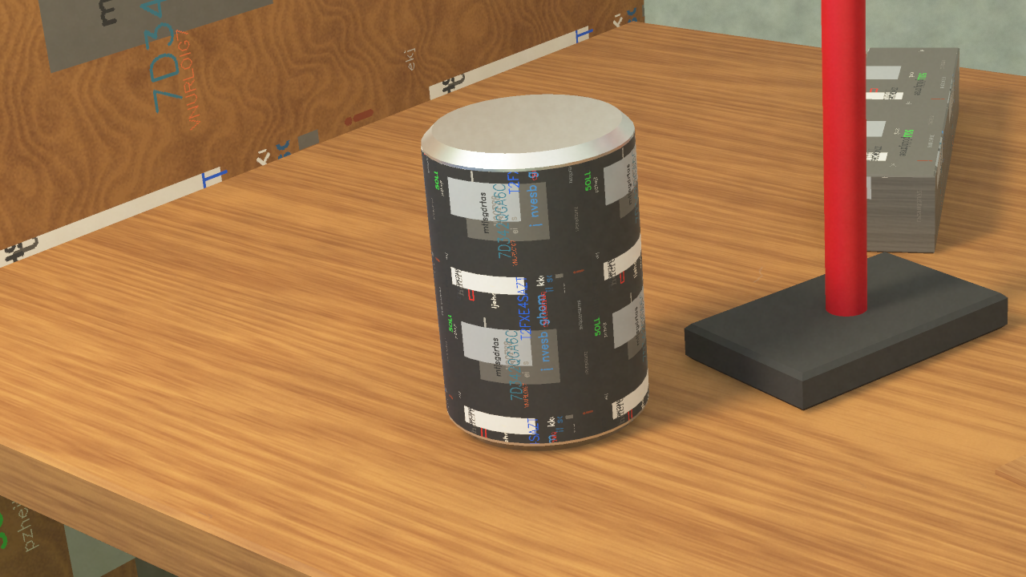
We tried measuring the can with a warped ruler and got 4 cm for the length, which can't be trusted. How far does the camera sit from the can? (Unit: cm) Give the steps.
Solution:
Actual span ≈ 12.6 cm
Opposite edges: (525, 95), (545, 449)
Span in pixels = sqrt((545 - 525)^2 + (449 - 95)^2) = 355 px
Focal length ≈ 1920 px
Depth = focal length * actual span / span in pixels = 1920 * 12.6 / 355 = 68.1 cm
